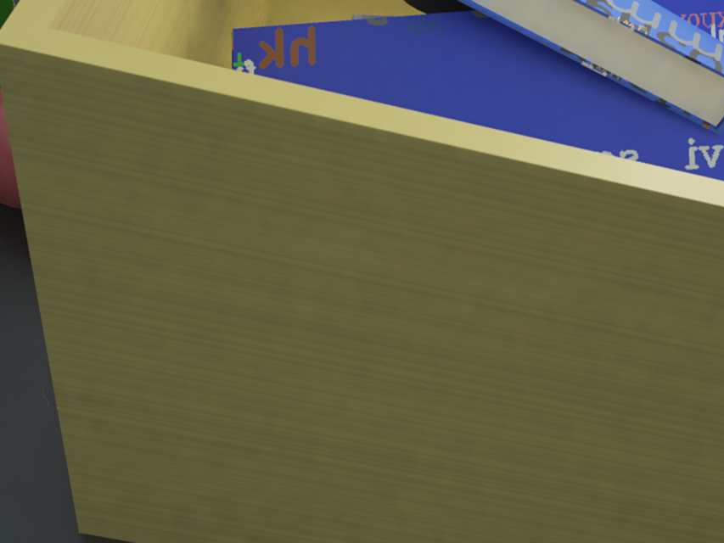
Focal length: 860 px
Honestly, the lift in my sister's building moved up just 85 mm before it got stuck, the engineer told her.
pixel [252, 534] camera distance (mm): 303
